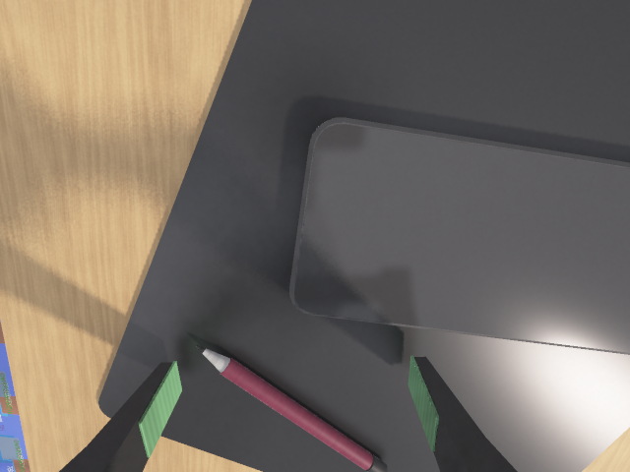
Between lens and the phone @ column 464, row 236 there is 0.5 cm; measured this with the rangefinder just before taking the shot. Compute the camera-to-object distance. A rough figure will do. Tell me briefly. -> That 0.5 cm doesn't fit this picture. I'd estimate 11 cm.
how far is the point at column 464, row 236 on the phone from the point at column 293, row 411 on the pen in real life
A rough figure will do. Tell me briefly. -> It comes to 10 cm.
